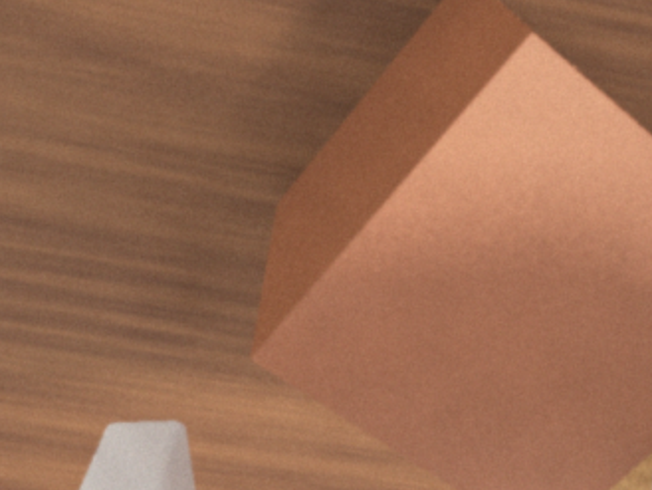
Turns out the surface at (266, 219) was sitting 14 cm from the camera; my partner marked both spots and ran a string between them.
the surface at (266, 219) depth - 14 cm.
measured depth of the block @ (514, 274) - 9 cm.
